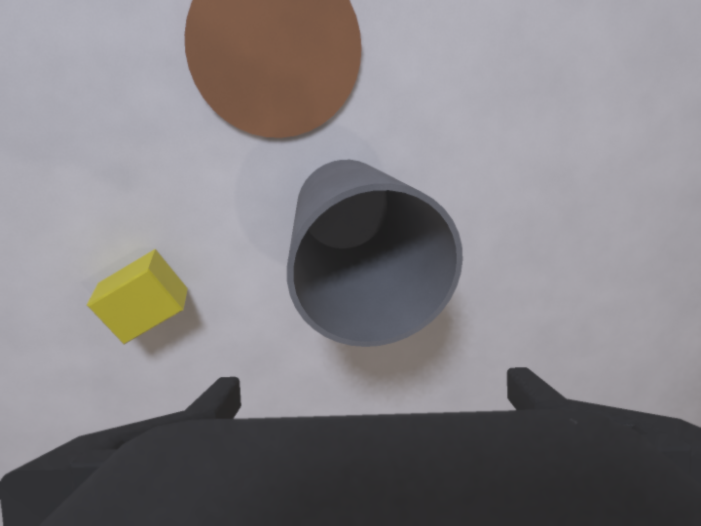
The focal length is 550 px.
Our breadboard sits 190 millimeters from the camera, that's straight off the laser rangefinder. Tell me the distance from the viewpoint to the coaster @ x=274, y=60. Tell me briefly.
That's 290 millimeters.
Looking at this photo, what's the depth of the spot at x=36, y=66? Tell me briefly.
Its depth is about 276 millimeters.
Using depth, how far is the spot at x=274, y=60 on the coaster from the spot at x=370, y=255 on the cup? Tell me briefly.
About 122 millimeters, straight-line.
